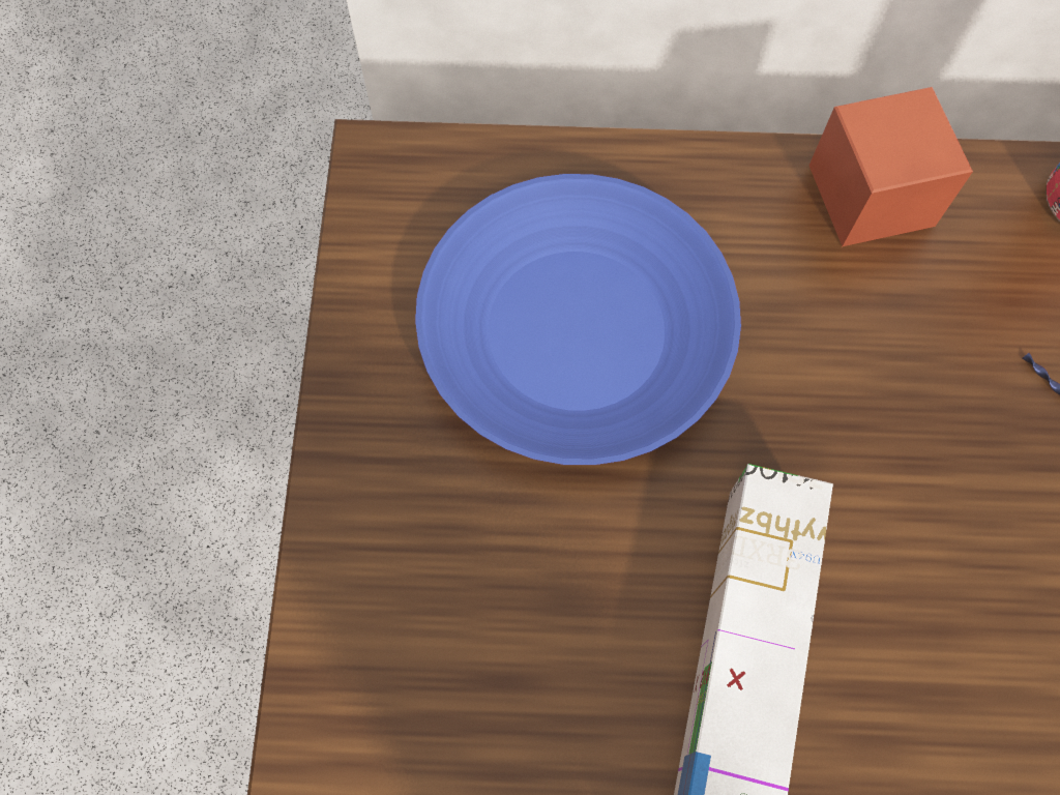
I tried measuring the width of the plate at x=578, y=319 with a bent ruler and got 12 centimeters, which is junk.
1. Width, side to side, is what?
Something like 16.2 centimeters.
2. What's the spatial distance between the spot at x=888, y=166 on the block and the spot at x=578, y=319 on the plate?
Straight line: 17.2 centimeters.
